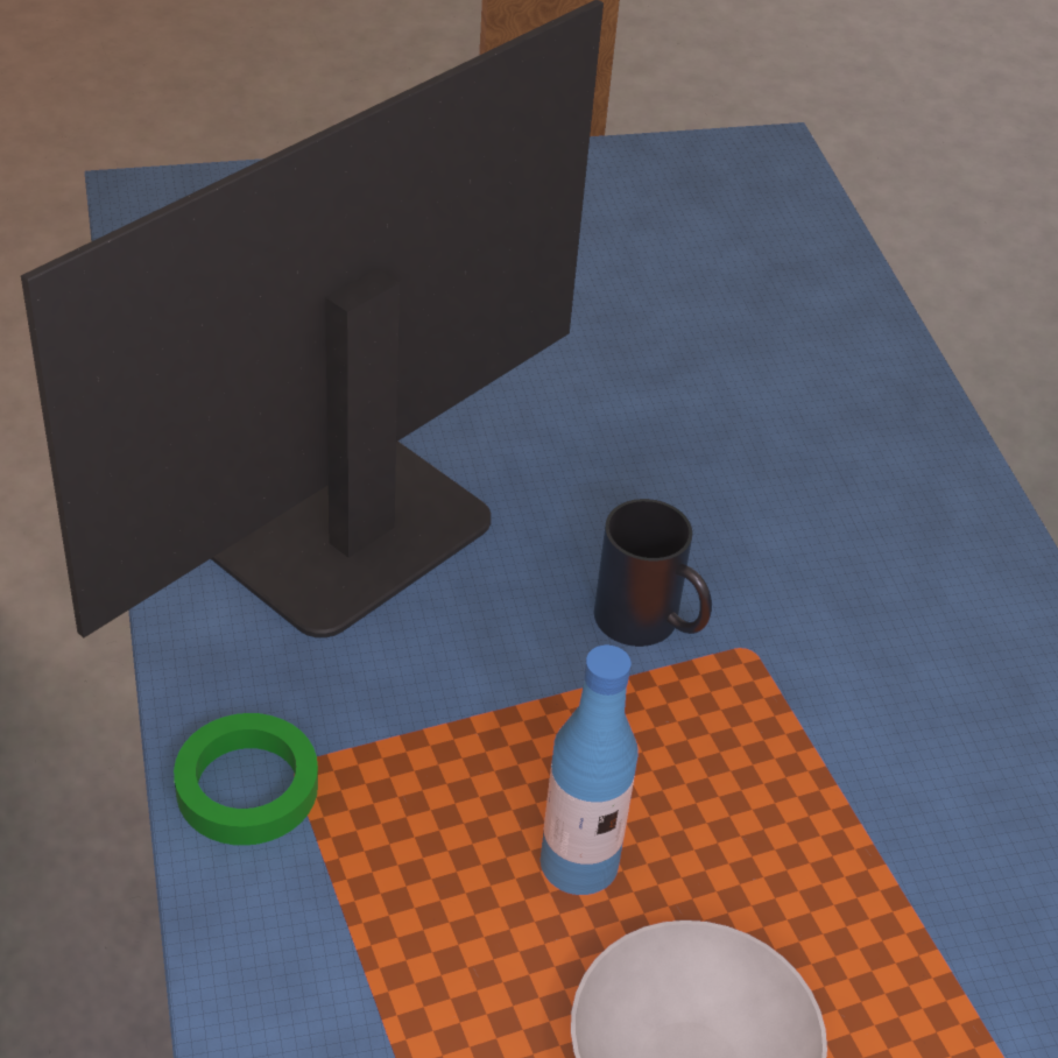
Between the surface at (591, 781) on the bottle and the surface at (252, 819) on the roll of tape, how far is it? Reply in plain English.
Around 27 cm.
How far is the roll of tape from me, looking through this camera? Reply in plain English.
That's 137 cm.
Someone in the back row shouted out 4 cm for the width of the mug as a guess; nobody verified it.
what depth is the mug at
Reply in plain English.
Depth: 150 cm.
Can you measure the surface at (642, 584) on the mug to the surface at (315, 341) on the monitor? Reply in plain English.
33 cm
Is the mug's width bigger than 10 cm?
No.
